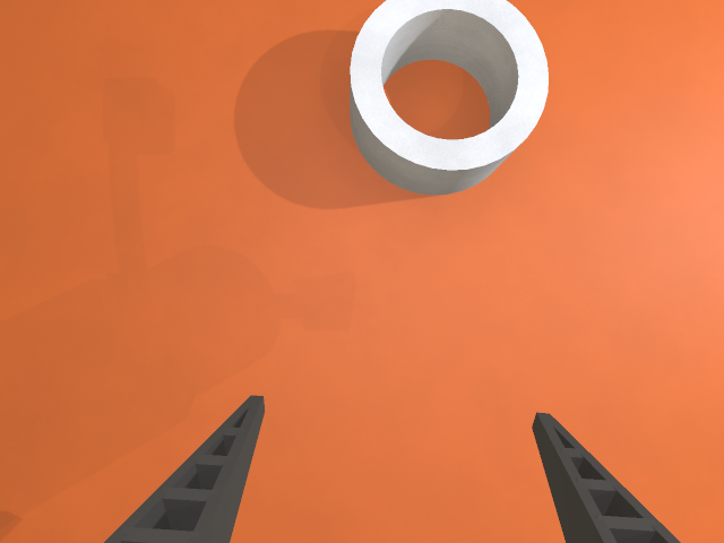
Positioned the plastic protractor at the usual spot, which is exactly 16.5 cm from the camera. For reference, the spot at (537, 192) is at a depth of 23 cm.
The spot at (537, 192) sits 23 cm from the camera.
